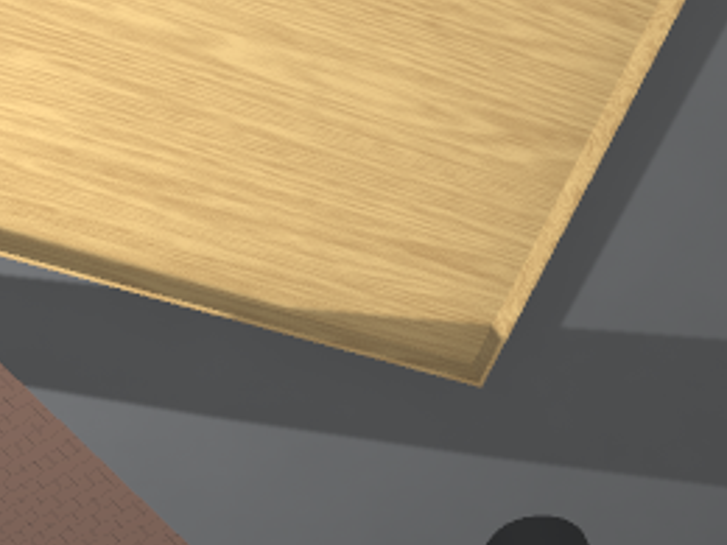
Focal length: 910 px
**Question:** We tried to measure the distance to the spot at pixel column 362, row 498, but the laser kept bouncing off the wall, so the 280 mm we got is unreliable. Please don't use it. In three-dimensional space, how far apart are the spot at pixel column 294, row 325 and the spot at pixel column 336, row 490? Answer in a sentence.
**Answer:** It comes to 119 mm.

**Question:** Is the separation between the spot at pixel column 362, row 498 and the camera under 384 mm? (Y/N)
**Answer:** N

